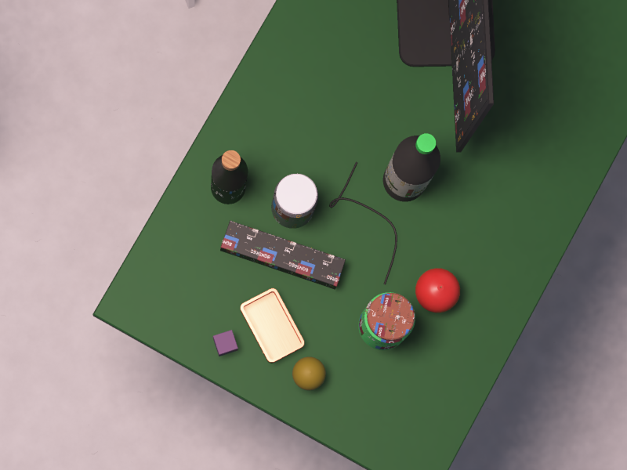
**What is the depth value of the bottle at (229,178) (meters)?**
3 metres.

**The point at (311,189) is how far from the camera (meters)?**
3.1 metres.

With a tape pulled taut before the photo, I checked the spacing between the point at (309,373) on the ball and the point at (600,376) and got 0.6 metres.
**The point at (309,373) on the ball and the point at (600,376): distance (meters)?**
0.6 metres.

